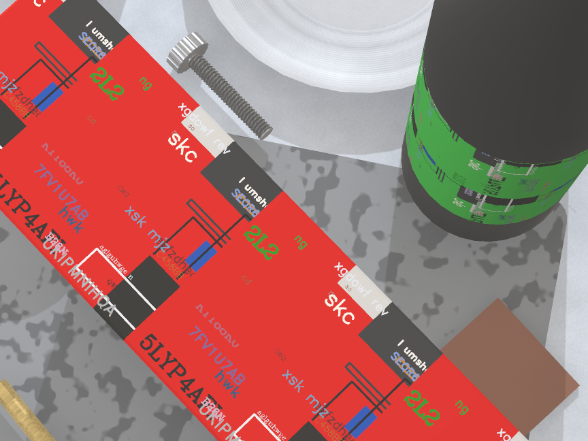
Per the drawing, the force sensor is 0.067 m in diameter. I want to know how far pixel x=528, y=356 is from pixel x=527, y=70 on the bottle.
approximately 0.224 m
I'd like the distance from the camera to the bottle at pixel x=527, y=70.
approximately 0.481 m
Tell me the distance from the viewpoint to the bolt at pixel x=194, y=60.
approximately 0.694 m
